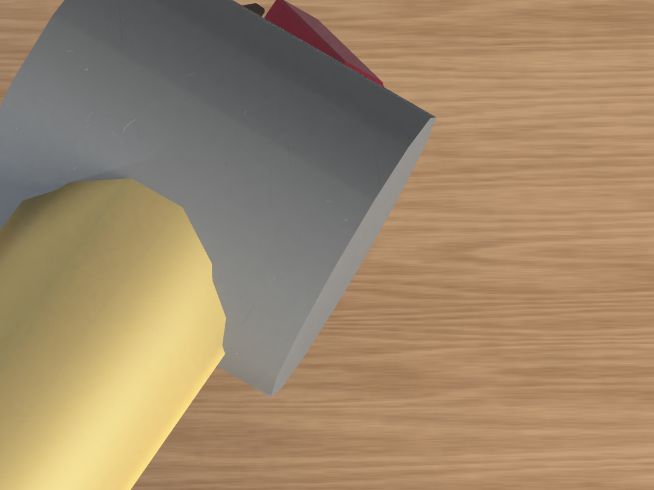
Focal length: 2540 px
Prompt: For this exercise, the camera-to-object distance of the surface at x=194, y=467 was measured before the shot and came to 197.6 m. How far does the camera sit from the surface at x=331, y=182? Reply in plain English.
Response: Approximately 63.2 centimetres.

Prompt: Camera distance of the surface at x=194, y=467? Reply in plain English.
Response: About 197.6 centimetres, going by the photo. Is 197.6 m a typo?

